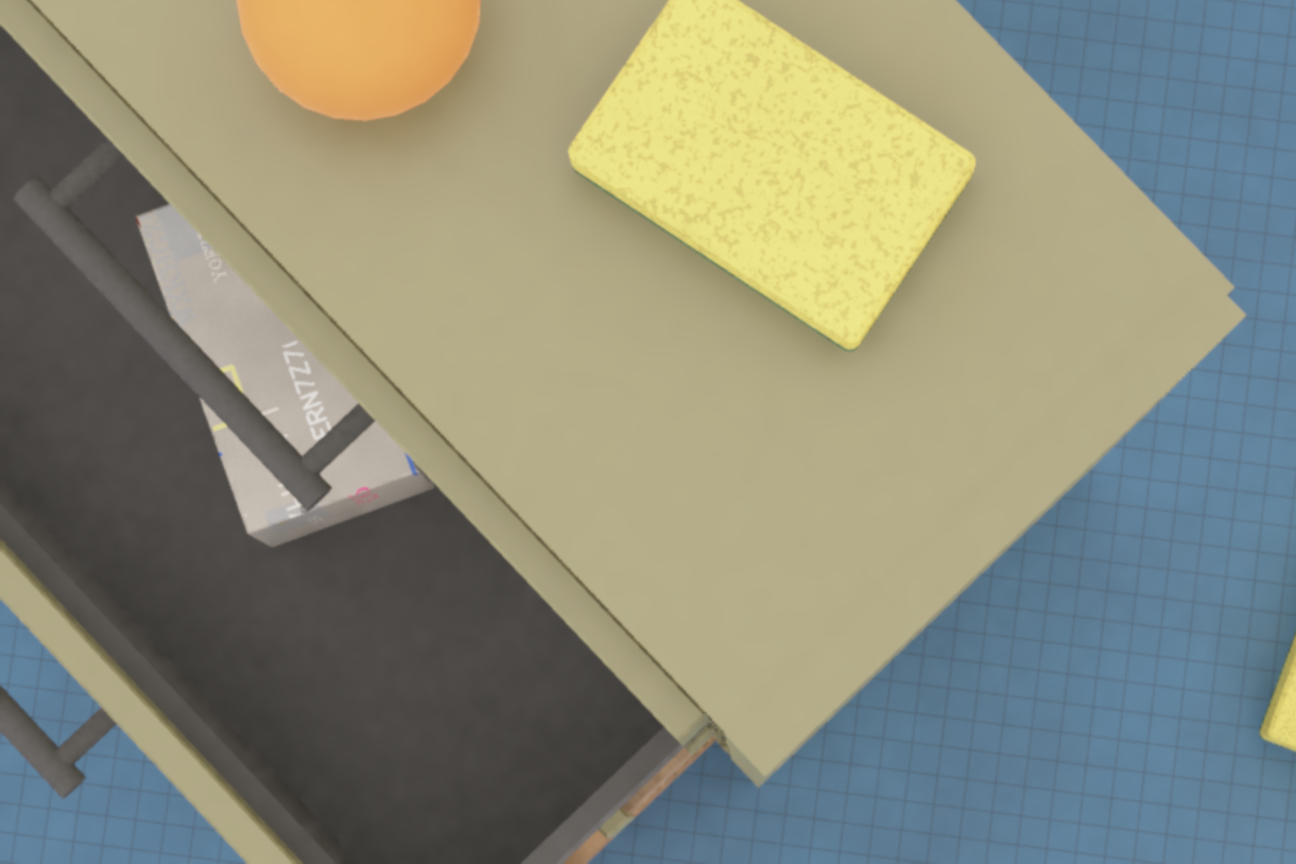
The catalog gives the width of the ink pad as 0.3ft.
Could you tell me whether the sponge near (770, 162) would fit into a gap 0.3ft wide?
Yes
